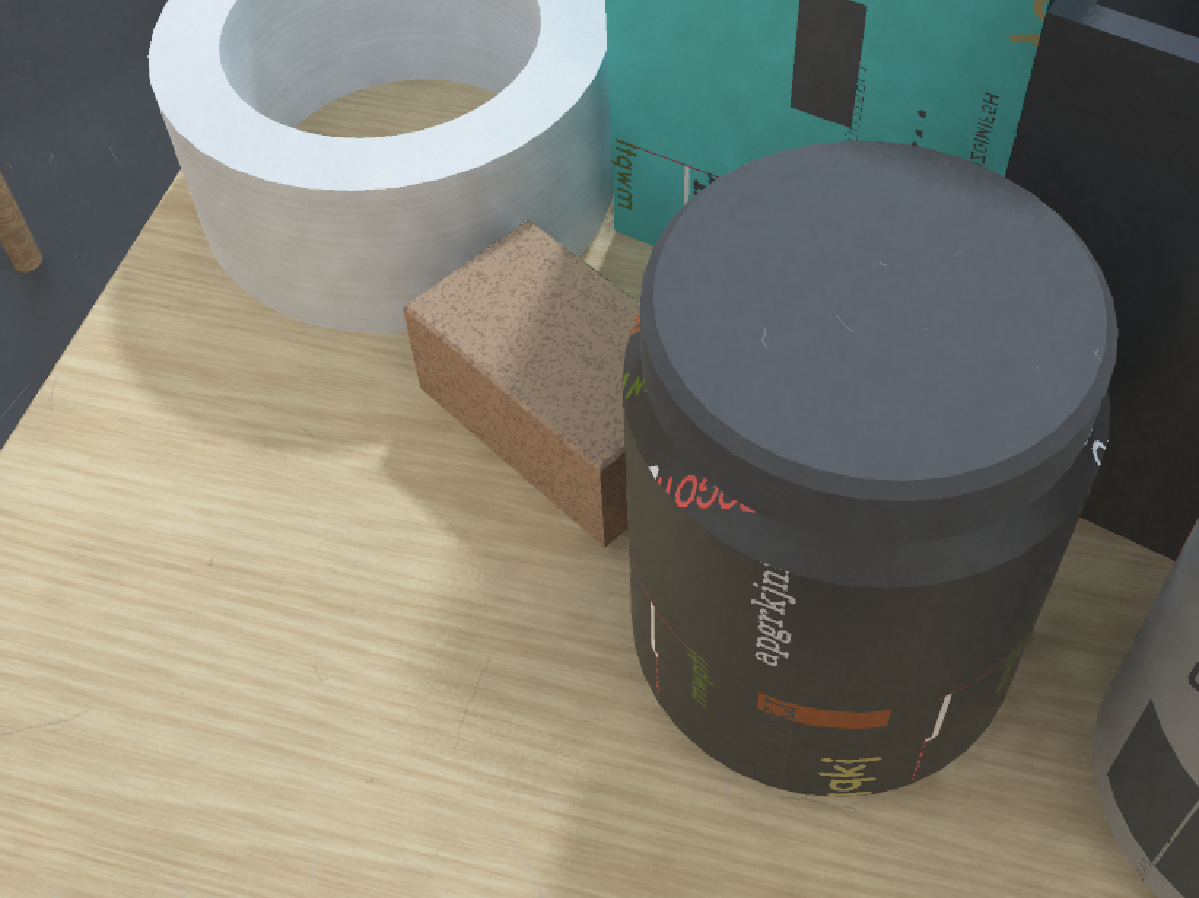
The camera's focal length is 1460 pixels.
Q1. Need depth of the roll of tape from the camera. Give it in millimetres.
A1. 390

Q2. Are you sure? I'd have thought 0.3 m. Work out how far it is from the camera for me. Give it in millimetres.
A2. 390

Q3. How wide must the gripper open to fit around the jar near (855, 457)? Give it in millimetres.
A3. 70

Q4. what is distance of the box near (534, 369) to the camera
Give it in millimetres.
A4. 303

